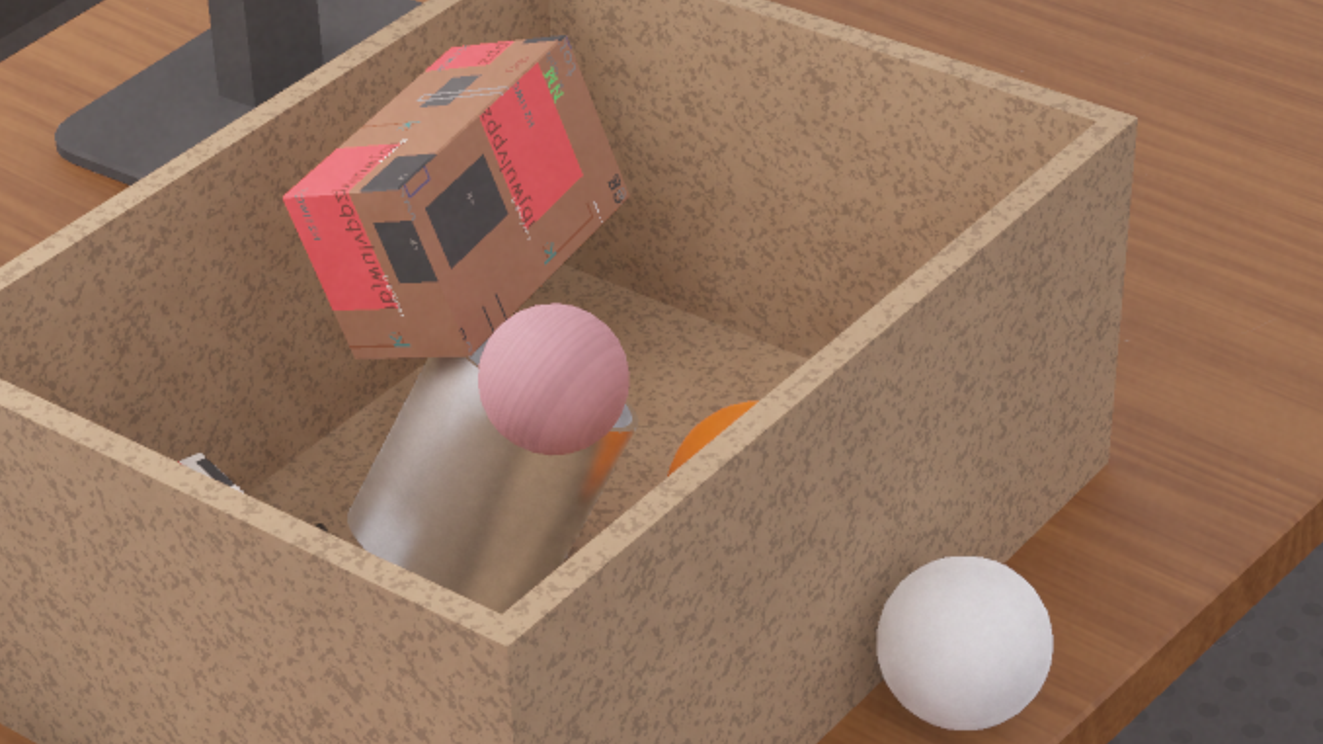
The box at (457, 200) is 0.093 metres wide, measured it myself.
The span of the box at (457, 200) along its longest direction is 0.136 metres.
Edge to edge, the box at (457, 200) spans 0.093 metres.
